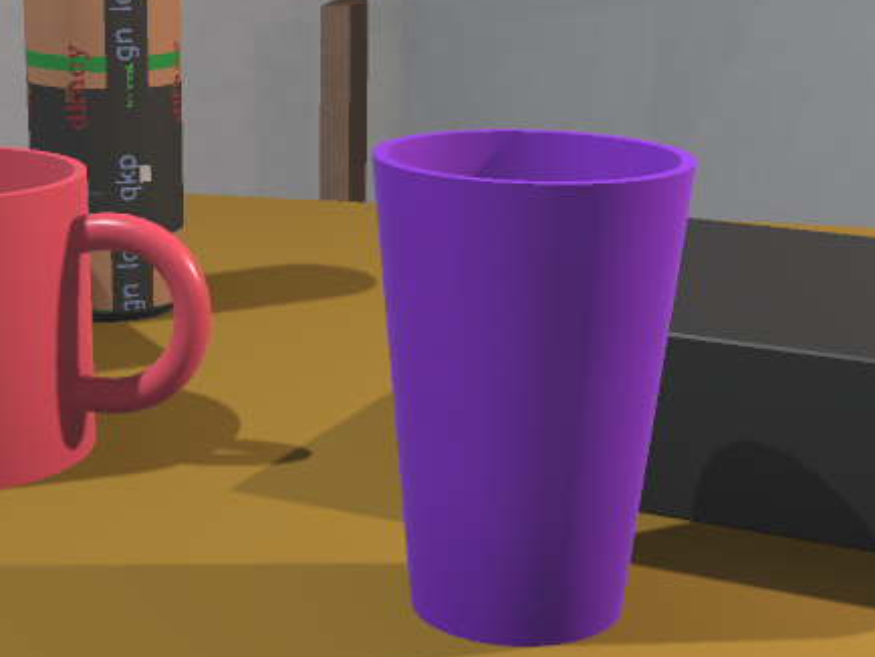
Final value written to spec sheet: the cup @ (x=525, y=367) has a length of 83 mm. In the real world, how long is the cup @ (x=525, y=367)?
83 mm
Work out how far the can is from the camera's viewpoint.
438 mm
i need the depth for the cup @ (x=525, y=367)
262 mm
